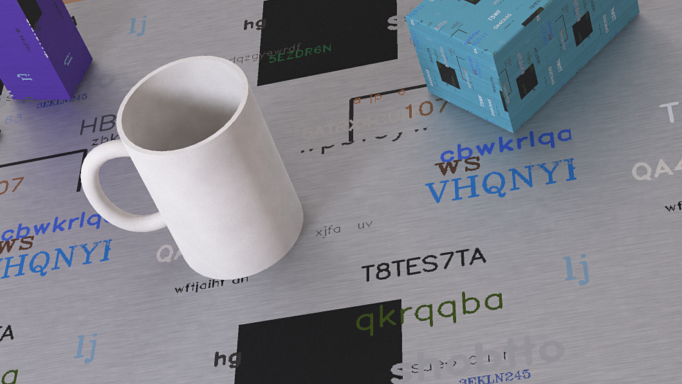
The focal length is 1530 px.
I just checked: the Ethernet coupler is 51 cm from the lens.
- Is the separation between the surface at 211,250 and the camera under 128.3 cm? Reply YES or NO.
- YES.
